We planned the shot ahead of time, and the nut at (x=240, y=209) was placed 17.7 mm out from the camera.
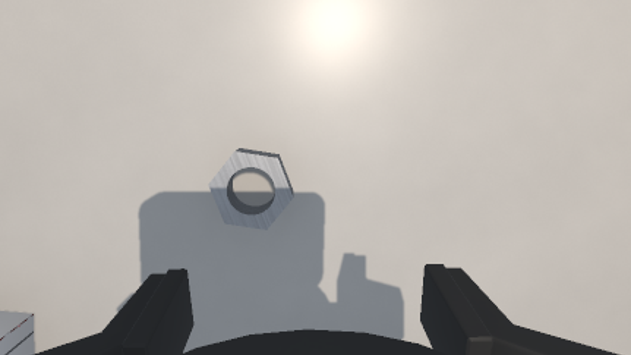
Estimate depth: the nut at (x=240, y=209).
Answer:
Roughly 17.7 centimeters. The 17.7 mm figure must have the wrong number or unit.
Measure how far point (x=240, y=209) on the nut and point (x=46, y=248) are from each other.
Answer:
9.8 centimeters
